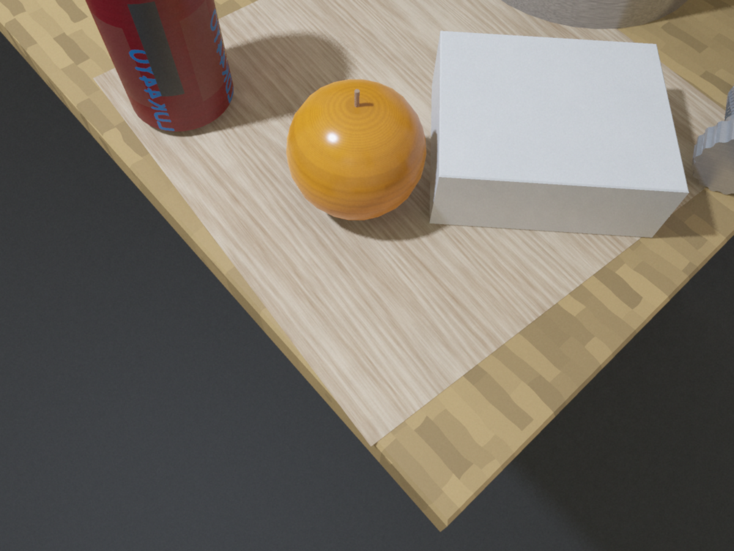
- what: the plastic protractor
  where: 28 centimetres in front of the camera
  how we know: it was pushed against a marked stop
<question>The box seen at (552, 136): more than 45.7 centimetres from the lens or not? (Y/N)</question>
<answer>N</answer>
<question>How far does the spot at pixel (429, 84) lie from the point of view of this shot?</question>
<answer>Around 42 centimetres</answer>
